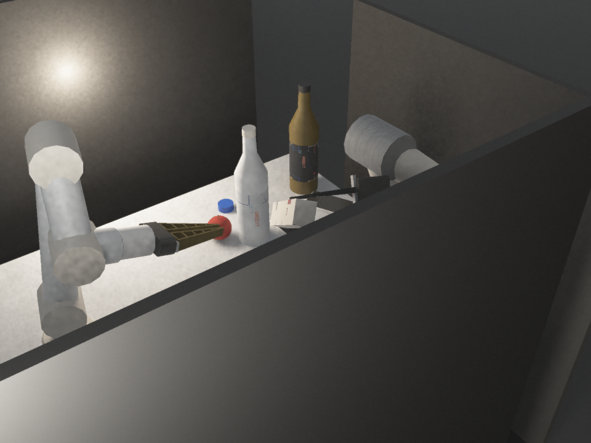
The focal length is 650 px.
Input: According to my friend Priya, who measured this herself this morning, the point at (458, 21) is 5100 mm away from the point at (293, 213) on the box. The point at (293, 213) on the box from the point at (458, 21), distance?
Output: 5100 mm.
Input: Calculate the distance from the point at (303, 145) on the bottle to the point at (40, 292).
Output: 982 mm.
